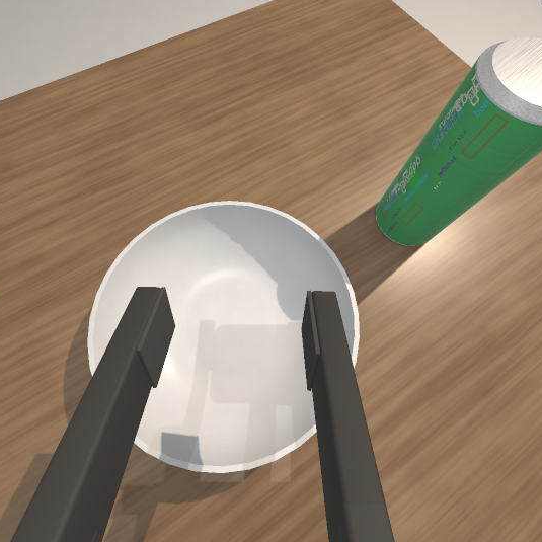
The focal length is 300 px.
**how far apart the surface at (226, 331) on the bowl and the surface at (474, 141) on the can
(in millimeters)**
~184 mm

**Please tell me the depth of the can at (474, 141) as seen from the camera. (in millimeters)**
~147 mm

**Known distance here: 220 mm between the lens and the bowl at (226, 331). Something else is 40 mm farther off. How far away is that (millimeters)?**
260 mm

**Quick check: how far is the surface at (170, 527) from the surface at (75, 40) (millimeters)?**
~1656 mm

